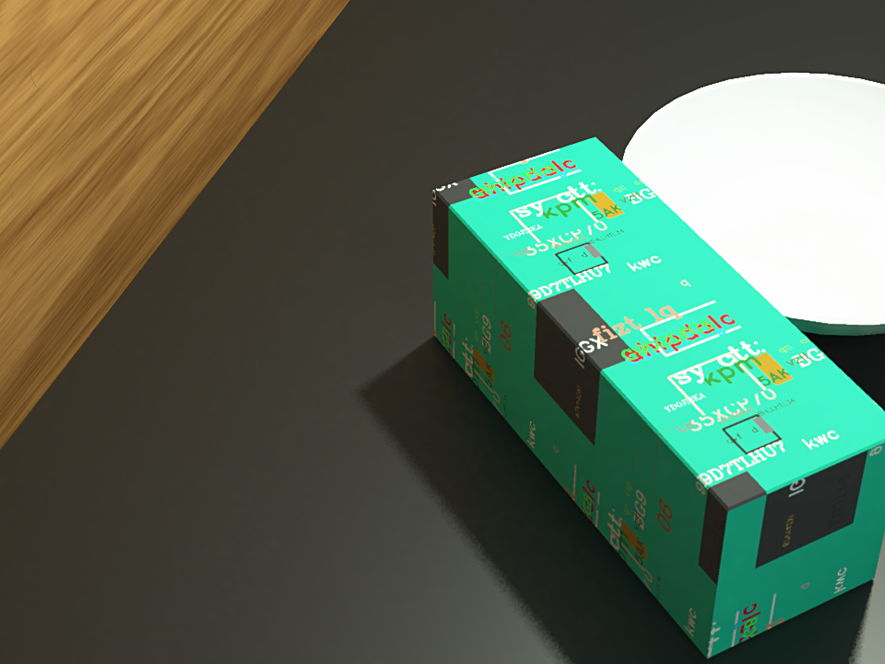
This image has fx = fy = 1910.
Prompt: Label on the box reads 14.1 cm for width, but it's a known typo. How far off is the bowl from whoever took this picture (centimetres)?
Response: 82.7

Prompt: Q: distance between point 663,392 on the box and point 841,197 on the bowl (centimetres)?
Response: 23.1

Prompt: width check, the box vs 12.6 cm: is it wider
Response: no

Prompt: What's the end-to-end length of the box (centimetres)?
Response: 20.2

